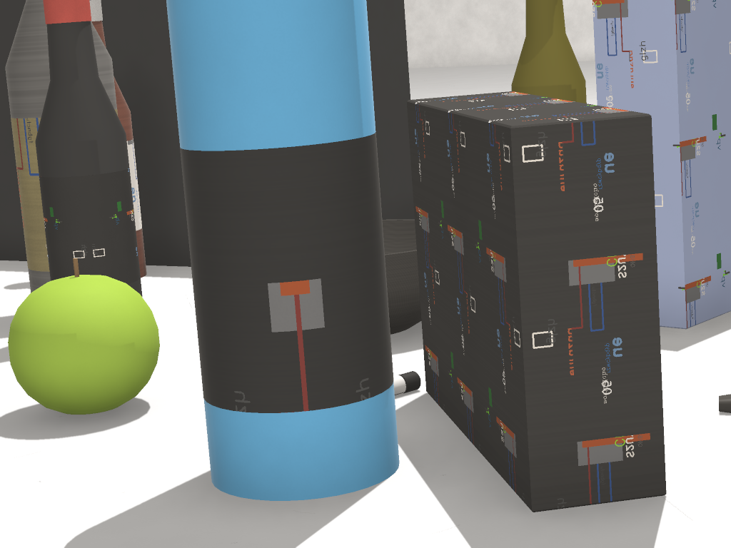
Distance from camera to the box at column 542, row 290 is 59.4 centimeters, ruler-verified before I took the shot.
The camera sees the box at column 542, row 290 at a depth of 59.4 centimeters.
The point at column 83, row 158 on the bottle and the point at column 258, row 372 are 36.6 centimeters apart.
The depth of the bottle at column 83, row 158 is 95.8 centimeters.
